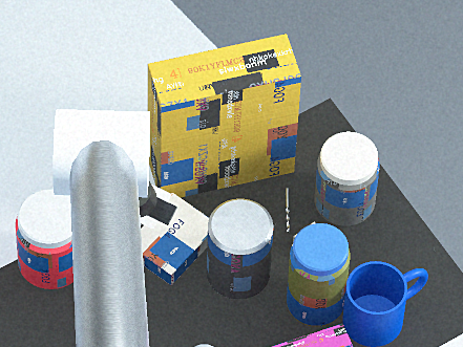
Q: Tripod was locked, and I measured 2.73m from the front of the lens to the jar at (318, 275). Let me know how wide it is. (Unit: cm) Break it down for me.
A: Distance from the camera ≈ 273.0 cm (as stated)
Endpoints: (289, 271), (346, 278)
Size in pixels = √((346 - 289)² + (278 - 271)²) = 57 px
Focal length ≈ 3060 px
True size = distance from the camera · size in pixels / focal length = 273.0 · 57 / 3060 = 5.1 cm
